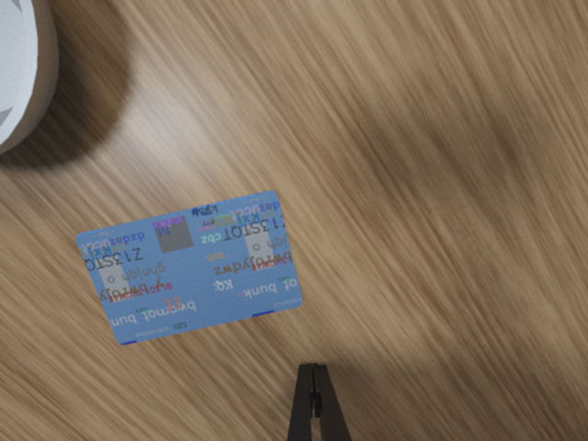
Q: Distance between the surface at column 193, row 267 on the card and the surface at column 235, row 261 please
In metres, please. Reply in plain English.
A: About 0.018 m apart.
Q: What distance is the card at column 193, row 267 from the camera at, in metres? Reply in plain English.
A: Looks like 0.135 m.
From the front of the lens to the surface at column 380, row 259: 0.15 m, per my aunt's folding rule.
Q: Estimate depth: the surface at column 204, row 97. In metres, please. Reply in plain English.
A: 0.13 m from the camera.
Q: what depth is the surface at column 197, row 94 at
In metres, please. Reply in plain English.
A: 0.13 m from the camera.
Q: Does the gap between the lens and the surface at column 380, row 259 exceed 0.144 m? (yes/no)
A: Yes
